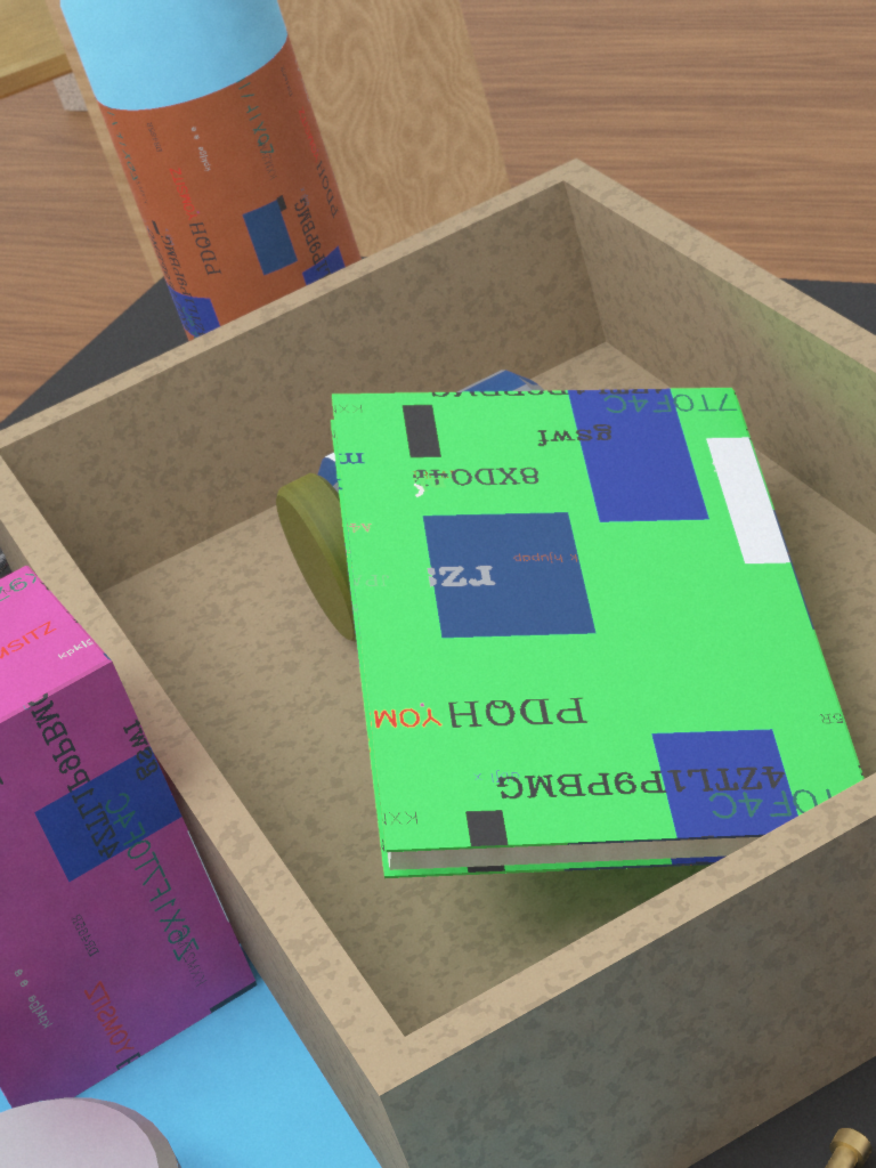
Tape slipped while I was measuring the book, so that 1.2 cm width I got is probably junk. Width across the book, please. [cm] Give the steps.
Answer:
Distance ≈ 66.7 cm
Endpoints: (357, 649), (802, 596)
Size in the image = √((802 − 357)² + (649 − 596)²) = 448 px
Focal length ≈ 2280 px
Real size = distance × size in the image ÷ focal length = 66.7 × 448 ÷ 2280 = 13.1 cm
